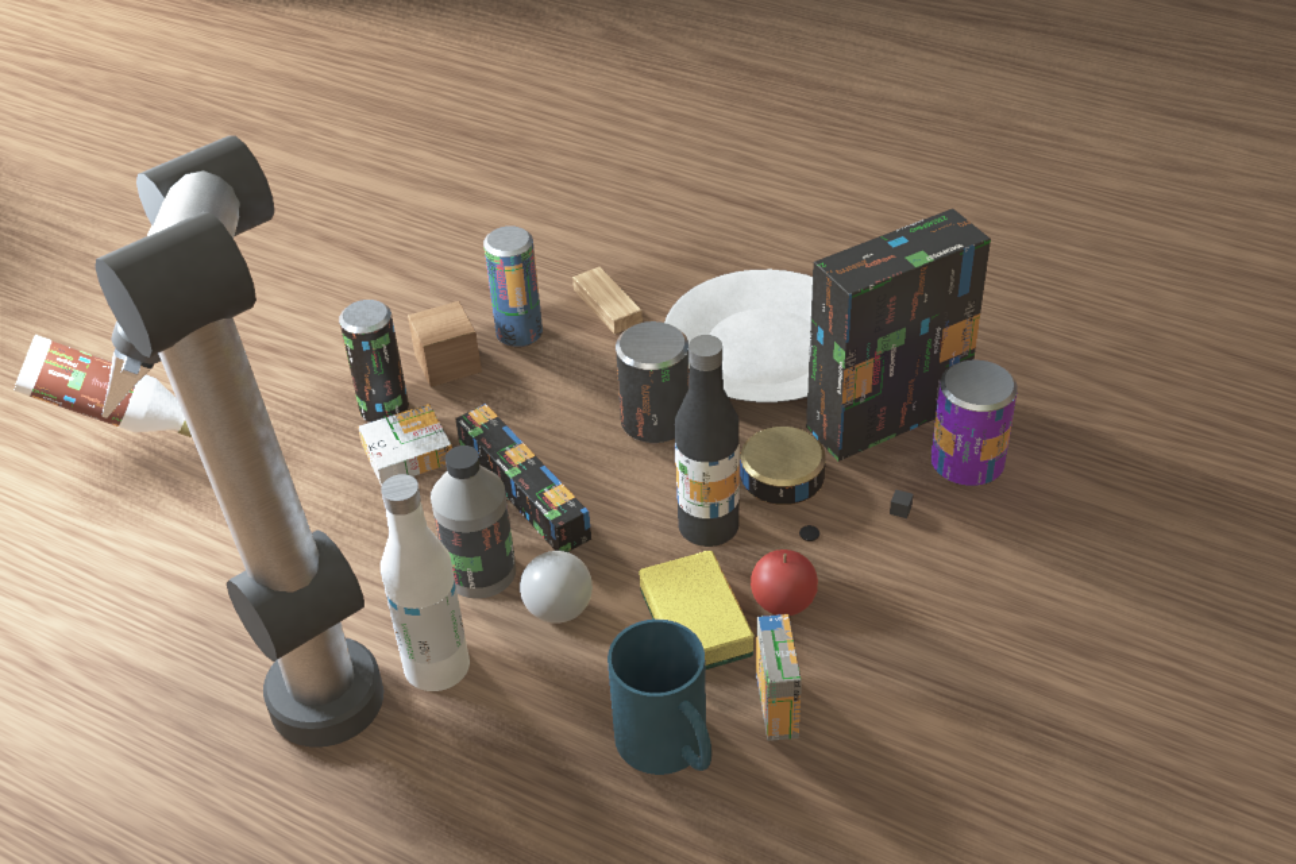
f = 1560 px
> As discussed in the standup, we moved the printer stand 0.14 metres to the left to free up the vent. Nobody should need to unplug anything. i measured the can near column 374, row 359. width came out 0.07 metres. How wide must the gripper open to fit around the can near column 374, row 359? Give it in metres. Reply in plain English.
The physical width of the can near column 374, row 359 comes out to 0.07 metres.
